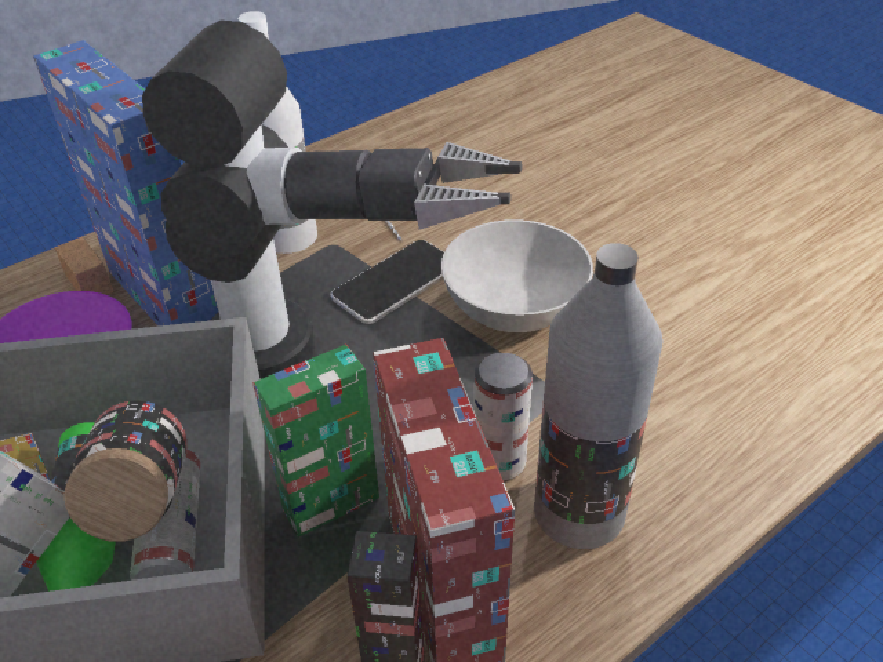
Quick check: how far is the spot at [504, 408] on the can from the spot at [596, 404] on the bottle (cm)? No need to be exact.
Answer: about 13cm
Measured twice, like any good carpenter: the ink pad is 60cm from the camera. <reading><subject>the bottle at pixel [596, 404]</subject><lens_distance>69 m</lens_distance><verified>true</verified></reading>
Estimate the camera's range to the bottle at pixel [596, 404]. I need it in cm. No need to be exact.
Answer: 69 m can't be right. It looks like about 69cm.
